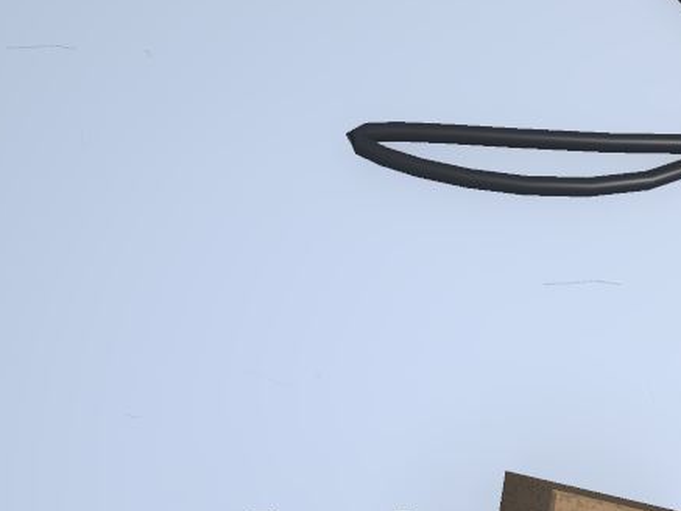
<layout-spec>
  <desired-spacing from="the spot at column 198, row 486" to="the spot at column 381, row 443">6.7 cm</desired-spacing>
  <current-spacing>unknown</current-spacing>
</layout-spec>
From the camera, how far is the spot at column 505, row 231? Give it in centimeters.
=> About 17.1 cm.
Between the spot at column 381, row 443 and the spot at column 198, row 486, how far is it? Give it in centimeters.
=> About 5.4 cm.
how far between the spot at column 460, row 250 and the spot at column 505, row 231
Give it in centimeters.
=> About 1.6 cm.
